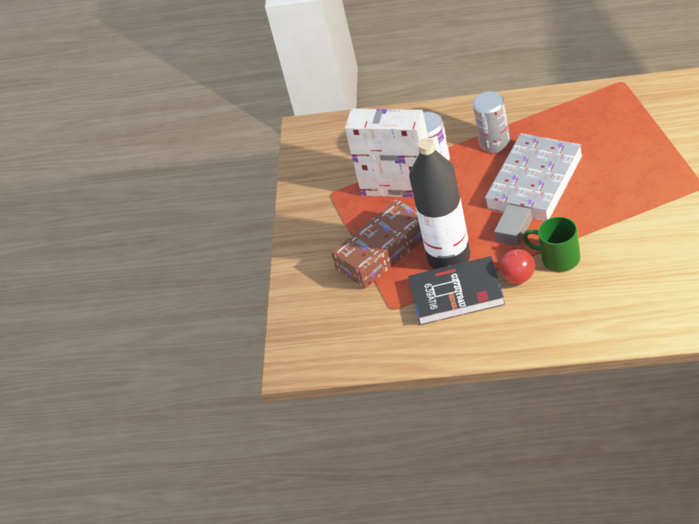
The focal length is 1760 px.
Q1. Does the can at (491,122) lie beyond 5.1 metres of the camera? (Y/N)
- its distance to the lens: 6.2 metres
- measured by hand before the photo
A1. Y.

